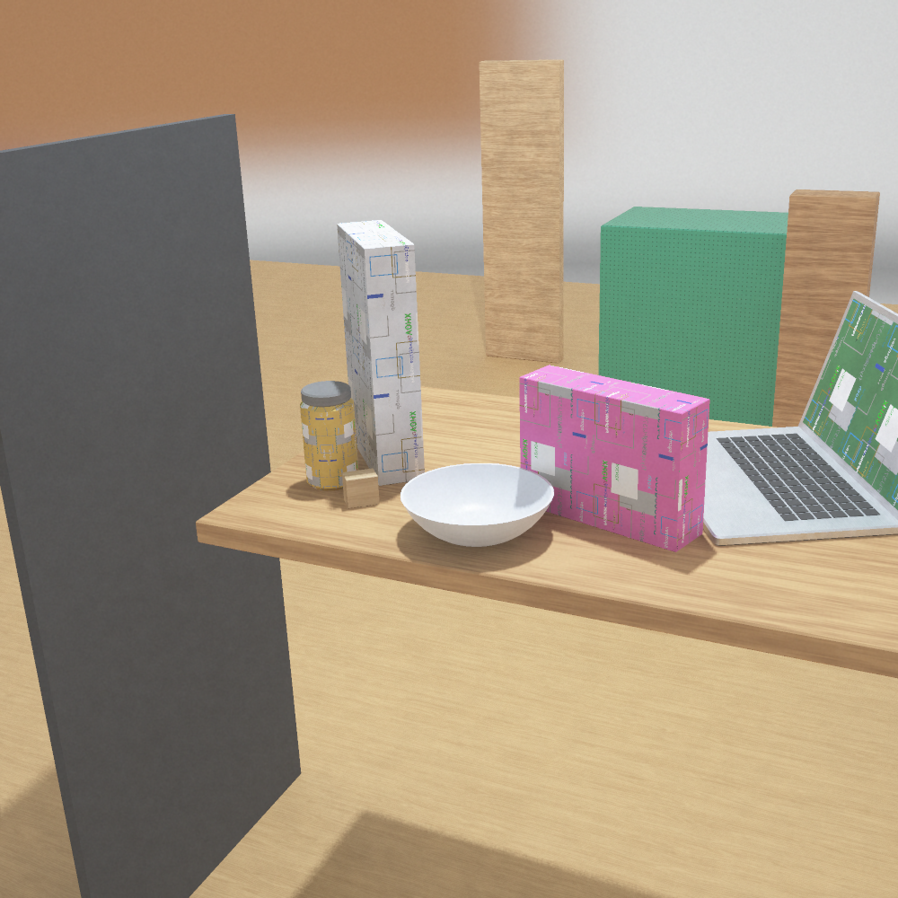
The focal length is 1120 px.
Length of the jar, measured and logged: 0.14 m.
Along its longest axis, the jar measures 0.14 m.
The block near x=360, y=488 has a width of 0.04 m.
